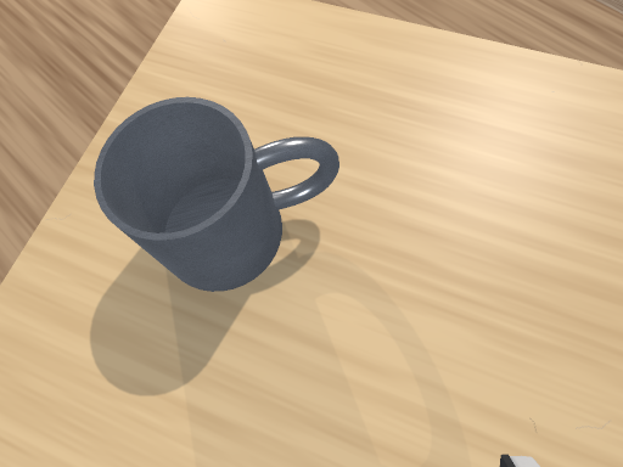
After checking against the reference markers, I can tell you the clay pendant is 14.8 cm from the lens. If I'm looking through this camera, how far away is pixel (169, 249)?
Maybe 21.1 cm.
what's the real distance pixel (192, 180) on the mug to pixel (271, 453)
About 15 cm apart.
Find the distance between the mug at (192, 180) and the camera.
I'd say 28.5 cm.
